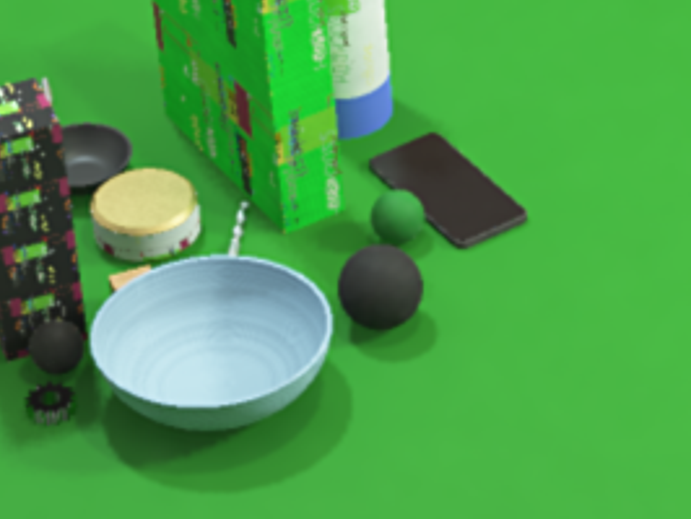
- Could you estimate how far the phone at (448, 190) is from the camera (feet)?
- It's 15 ft away.
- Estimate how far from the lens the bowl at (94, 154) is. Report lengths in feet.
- Close to 15 ft.
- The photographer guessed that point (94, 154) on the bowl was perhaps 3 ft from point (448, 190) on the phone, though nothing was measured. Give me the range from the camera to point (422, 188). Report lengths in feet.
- Roughly 15 ft from the viewpoint.
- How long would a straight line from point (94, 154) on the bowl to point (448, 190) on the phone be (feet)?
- That's roughly 1 ft.
